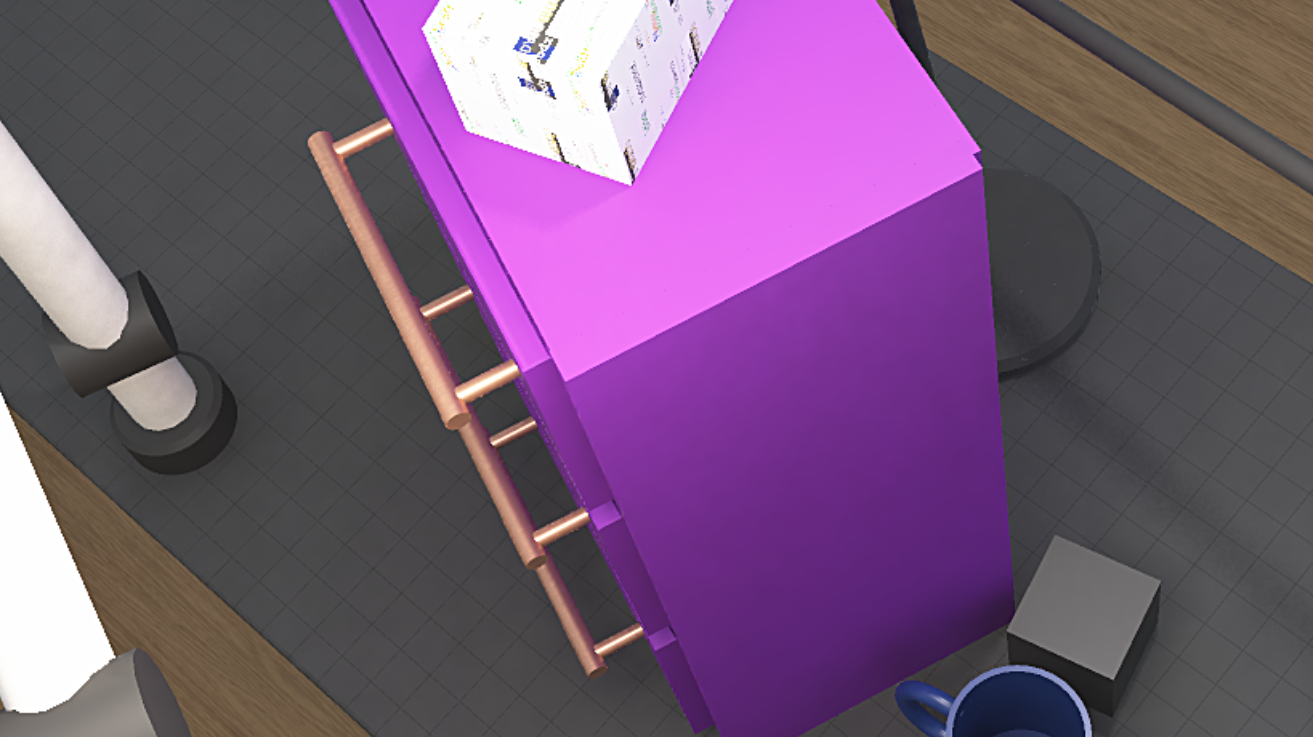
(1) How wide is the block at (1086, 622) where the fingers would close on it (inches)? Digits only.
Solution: 2.5
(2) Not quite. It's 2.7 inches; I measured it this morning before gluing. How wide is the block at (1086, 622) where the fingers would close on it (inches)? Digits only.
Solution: 2.7
